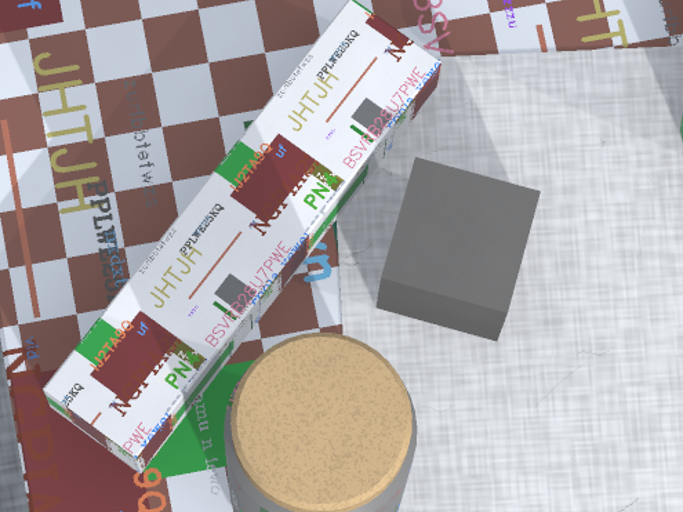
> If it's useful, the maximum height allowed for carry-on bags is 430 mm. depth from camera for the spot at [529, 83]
1072 mm
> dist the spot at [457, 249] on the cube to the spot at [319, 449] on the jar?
135 mm
